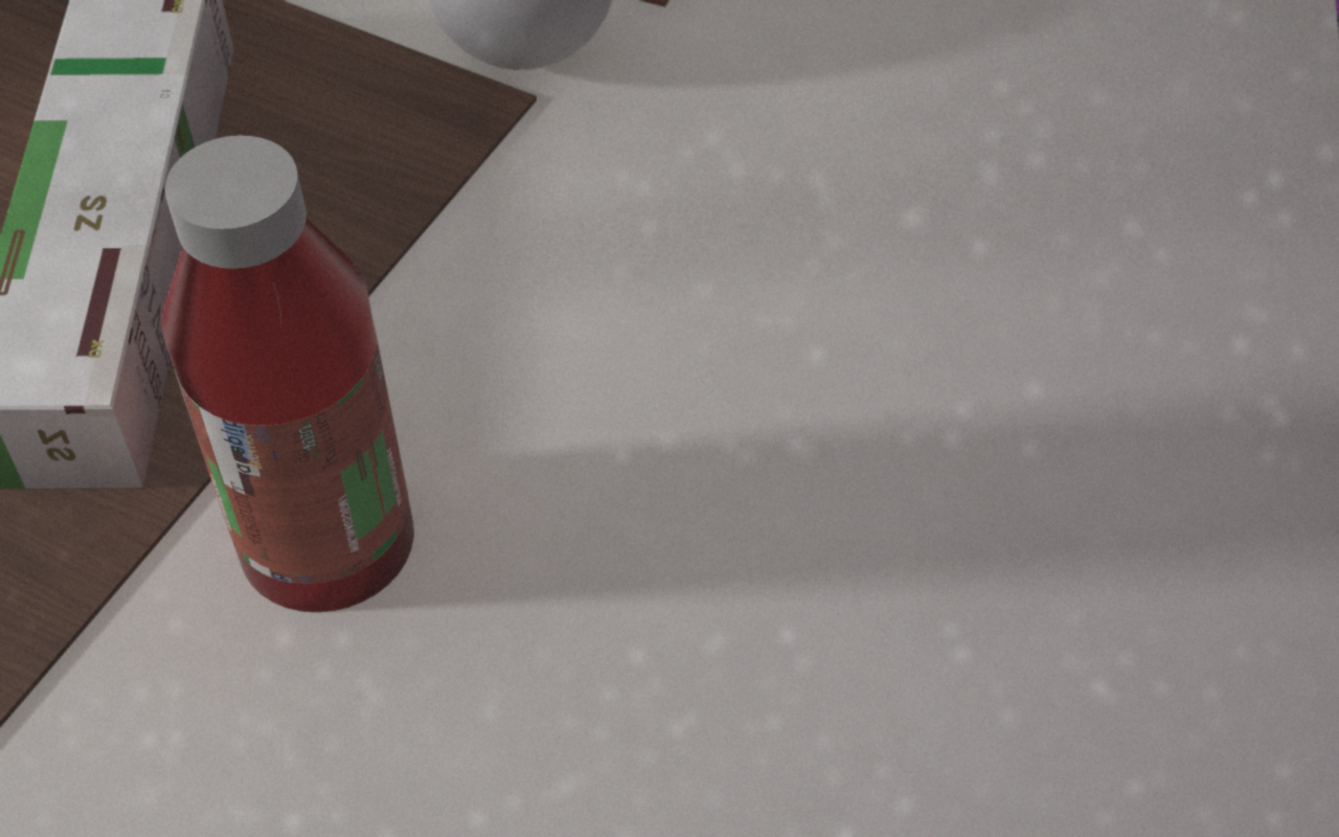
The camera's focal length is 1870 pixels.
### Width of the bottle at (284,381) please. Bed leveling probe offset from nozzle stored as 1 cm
4.9 cm

